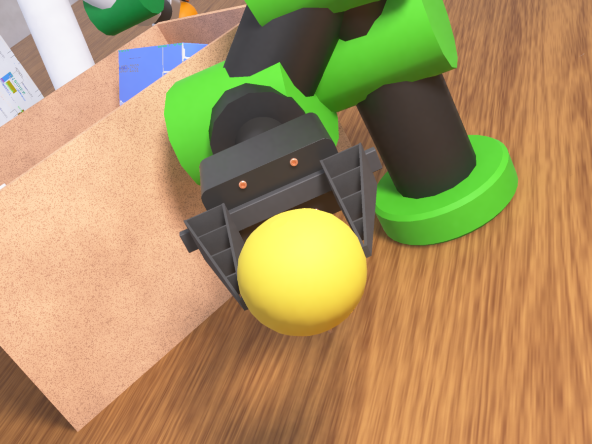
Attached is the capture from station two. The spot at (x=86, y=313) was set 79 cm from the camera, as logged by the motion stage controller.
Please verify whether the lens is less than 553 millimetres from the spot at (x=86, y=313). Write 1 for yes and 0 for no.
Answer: 0
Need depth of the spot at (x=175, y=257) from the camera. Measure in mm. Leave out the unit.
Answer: 840
